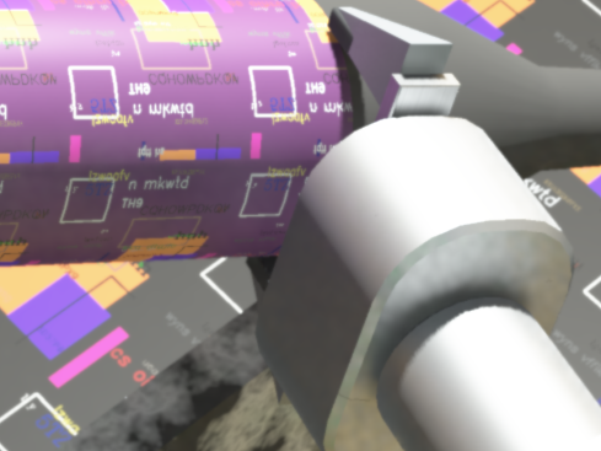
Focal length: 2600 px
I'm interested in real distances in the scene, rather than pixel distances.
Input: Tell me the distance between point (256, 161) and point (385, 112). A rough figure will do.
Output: approximately 0.04 meters
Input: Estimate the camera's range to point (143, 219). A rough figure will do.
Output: approximately 0.69 meters
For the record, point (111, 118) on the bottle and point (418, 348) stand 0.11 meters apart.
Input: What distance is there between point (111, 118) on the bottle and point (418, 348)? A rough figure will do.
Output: 0.11 meters
